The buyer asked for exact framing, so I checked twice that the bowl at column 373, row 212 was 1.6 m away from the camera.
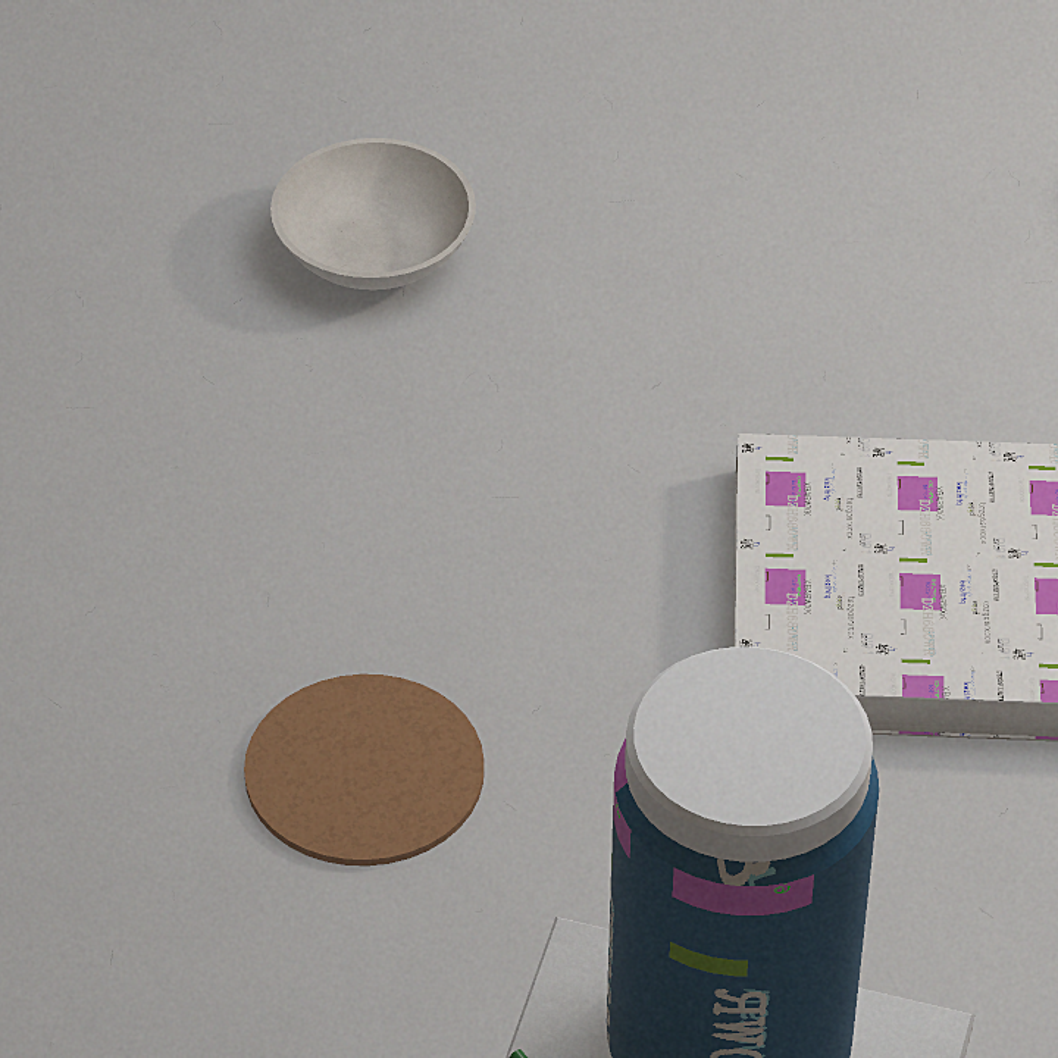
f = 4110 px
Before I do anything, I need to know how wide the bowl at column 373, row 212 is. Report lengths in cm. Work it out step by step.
Depth ≈ 160.0 cm (from the question)
Endpoints: (272, 213), (473, 213)
Size in the image = 473 - 272 = 201 px
True size = depth · size in the image / focal length = 160.0 · 201 / 4110 = 7.8 cm
